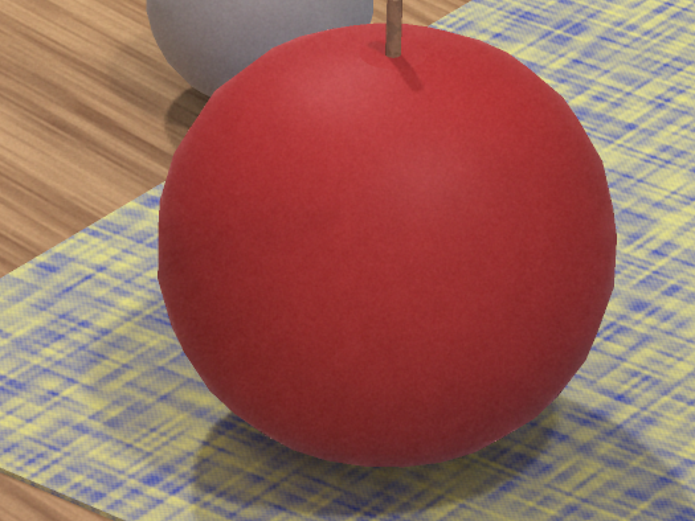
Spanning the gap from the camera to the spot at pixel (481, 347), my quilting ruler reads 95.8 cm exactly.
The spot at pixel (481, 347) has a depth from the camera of 95.8 cm.
